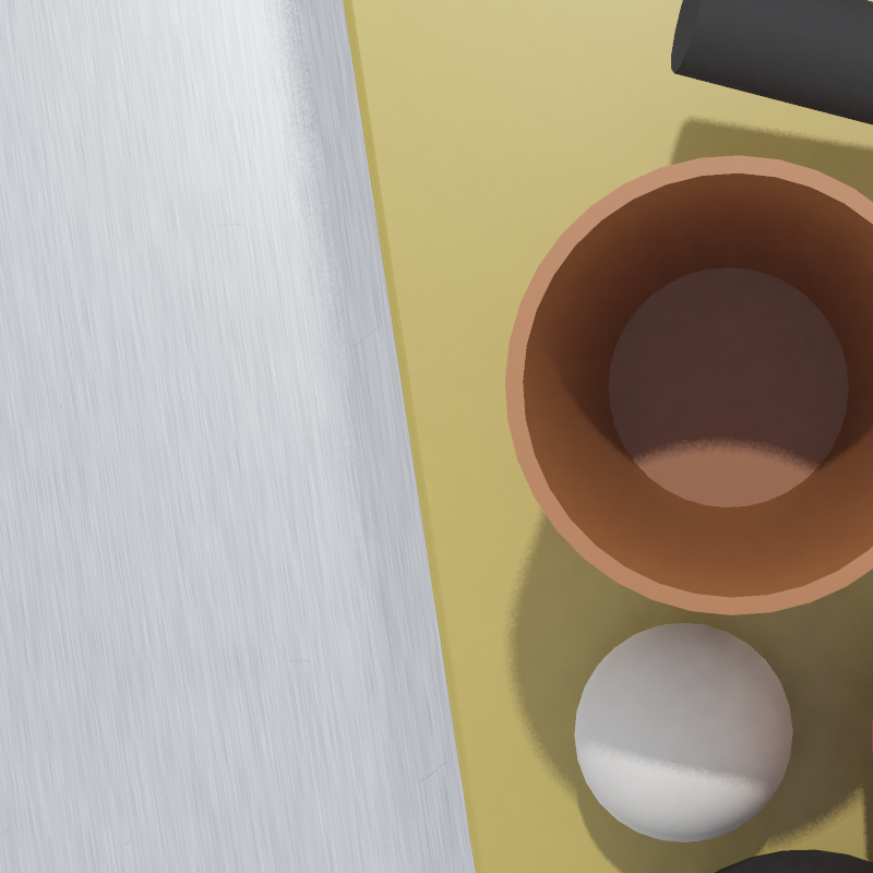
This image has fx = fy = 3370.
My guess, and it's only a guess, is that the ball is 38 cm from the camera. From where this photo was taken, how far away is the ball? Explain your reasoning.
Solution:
Real span ≈ 4.2 cm
Opposite edges: (607, 808), (760, 656)
Span in the image = √((760 - 607)² + (808 - 656)²) = 216 px
Distance from the camera = focal length × real span / span in the image = 3370 × 4.2 / 216 = 65.5 cm
